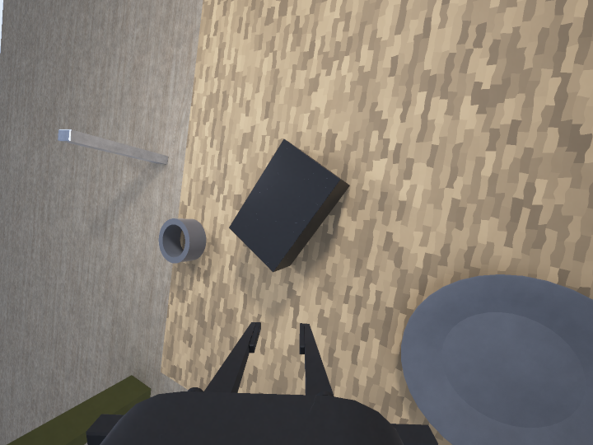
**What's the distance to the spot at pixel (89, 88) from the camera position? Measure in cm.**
about 201.8 cm

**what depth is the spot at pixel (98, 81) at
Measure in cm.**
about 195.9 cm

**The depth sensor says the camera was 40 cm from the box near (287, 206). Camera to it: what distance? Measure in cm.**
40 cm

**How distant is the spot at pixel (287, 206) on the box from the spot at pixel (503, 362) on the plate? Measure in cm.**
about 38.3 cm

